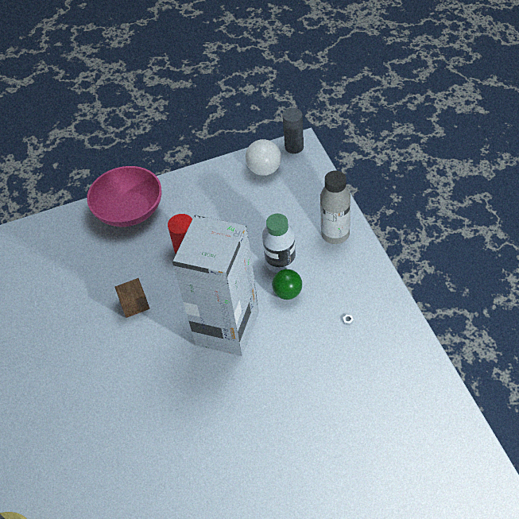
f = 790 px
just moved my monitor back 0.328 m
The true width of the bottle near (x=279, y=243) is 0.044 m.
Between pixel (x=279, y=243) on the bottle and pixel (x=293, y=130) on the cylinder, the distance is 0.234 m.
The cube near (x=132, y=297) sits 1.077 m from the camera.
